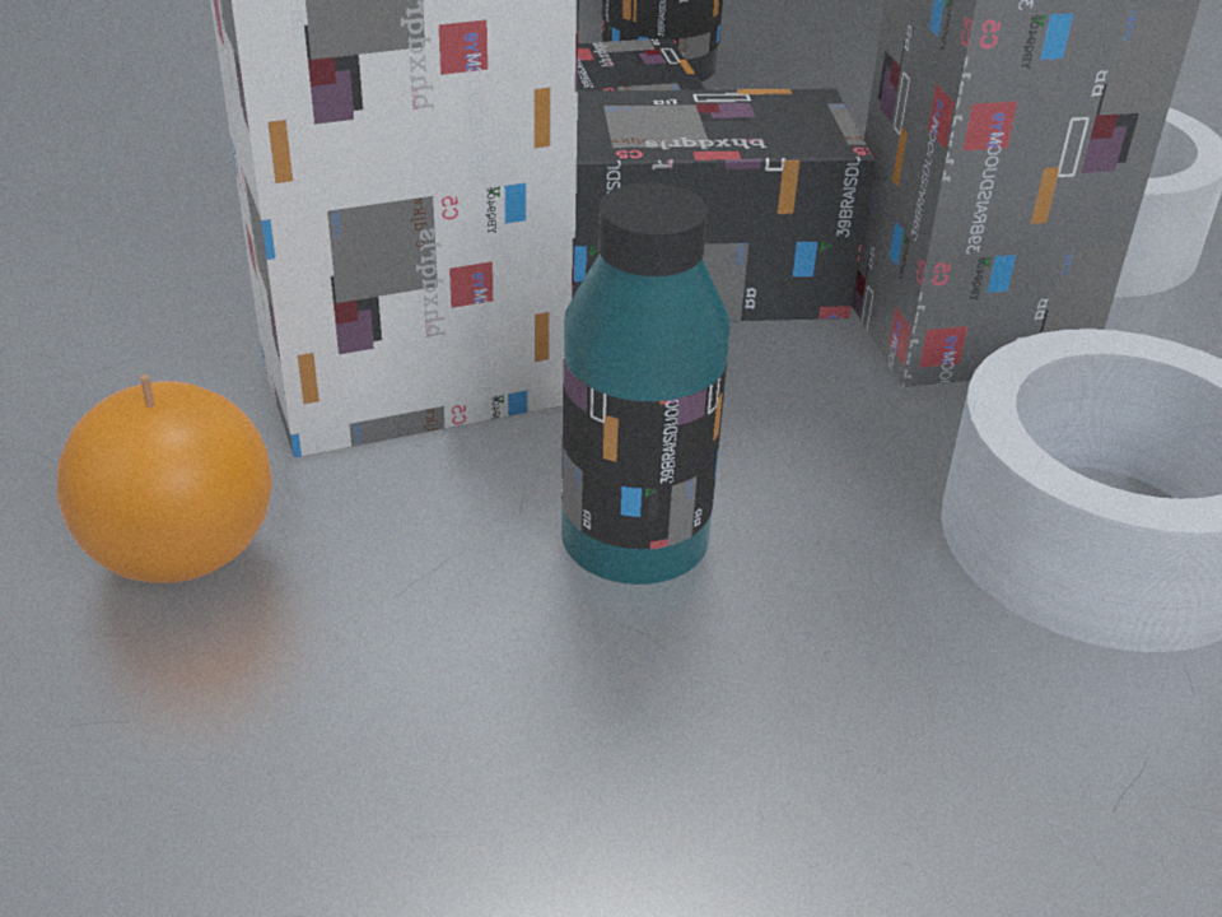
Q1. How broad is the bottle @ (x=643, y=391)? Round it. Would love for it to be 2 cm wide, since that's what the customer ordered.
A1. 5 cm

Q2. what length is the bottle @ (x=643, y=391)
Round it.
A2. 12 cm

